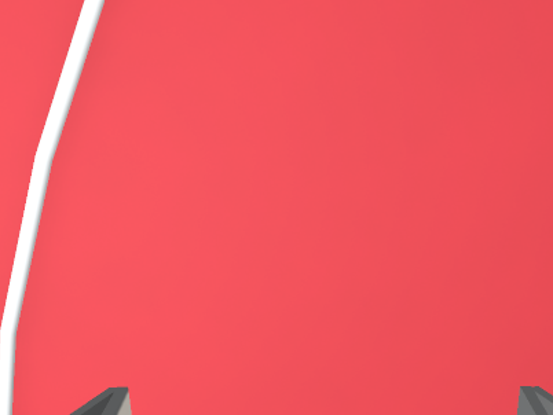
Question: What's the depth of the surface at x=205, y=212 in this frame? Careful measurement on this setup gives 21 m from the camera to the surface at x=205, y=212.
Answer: 21 m can't be right. It looks like about 20.8 cm.

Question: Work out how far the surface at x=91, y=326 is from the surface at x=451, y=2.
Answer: approximately 15.8 cm

